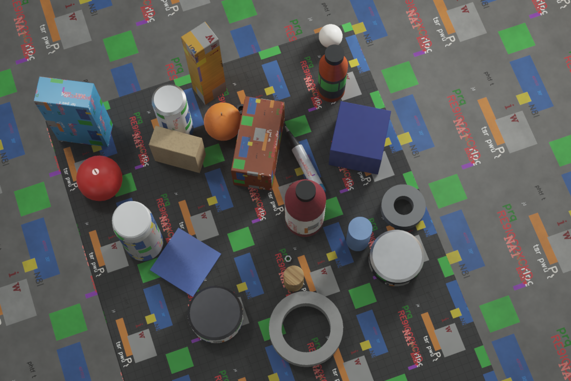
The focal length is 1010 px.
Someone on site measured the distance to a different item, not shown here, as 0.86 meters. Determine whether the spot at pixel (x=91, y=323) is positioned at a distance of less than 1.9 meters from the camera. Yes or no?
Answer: No.
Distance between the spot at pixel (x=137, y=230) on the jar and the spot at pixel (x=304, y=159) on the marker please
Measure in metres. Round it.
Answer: 0.3 meters.
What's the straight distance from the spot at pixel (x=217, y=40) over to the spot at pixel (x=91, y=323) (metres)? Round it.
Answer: 1.1 meters.
